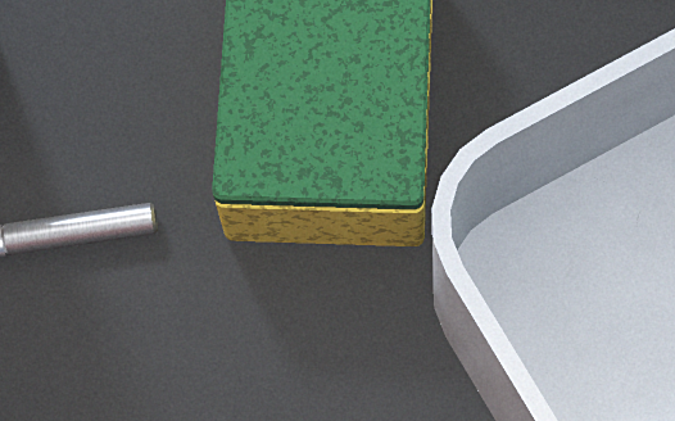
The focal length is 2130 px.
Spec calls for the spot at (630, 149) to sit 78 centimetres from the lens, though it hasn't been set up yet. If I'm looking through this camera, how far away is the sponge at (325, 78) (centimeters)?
The sponge at (325, 78) sits about 63.9 centimetres away.
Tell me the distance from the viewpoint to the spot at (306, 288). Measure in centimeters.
I'd estimate 66 centimetres.
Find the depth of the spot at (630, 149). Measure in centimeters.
Somewhere near 66.7 centimetres.
